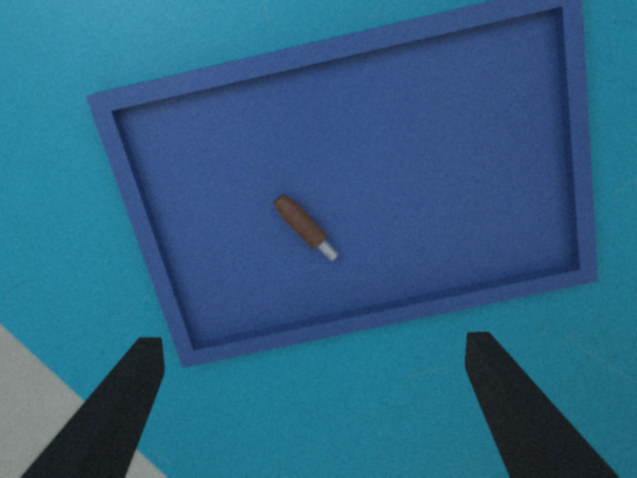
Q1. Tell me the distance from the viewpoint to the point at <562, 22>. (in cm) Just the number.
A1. 23.3

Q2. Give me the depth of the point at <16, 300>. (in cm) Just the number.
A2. 28.1

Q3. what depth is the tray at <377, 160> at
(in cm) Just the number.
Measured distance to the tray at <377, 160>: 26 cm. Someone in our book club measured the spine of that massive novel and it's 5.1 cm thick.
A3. 26

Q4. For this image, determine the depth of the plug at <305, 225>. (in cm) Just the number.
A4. 26

